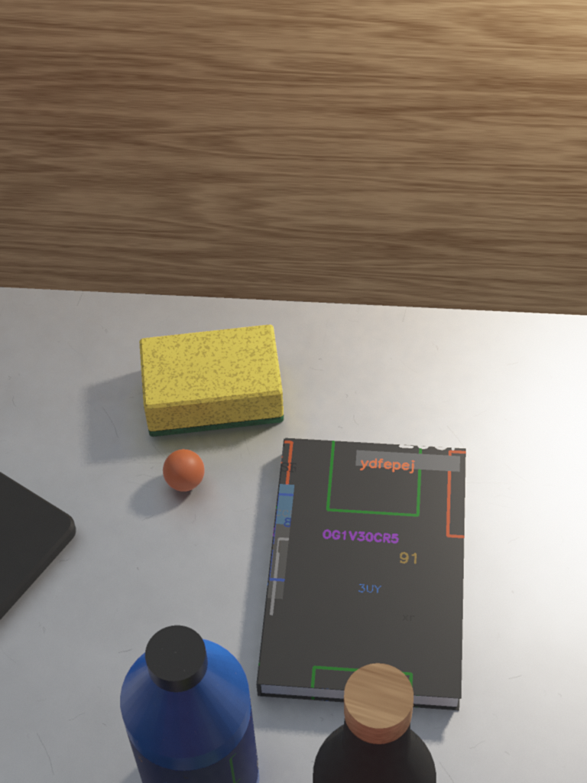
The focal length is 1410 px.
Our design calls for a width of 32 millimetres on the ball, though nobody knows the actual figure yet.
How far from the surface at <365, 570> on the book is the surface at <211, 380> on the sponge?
~171 millimetres.

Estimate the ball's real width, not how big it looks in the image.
~27 millimetres.

